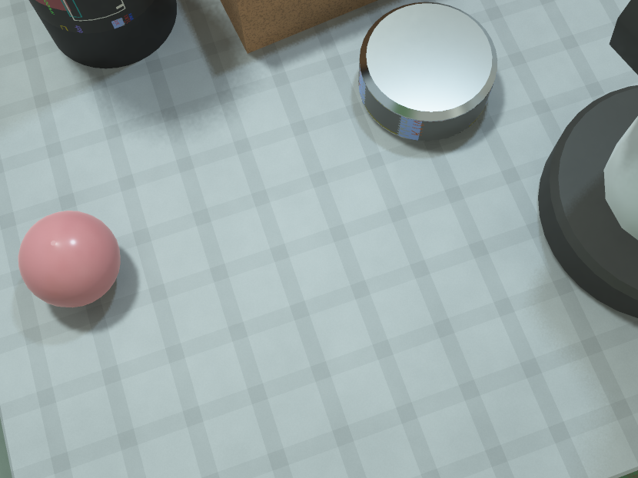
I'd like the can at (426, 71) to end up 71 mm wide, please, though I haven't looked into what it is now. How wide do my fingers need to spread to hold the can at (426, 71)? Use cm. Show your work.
Distance: about 46.5 cm
Opposite edges: (359, 71), (496, 71)
Apparent size = 496 - 359 = 137 px
Focal length: about 760 px
Physical size = distance * apparent size / focal length = 46.5 * 137 / 760 = 8.4 cm
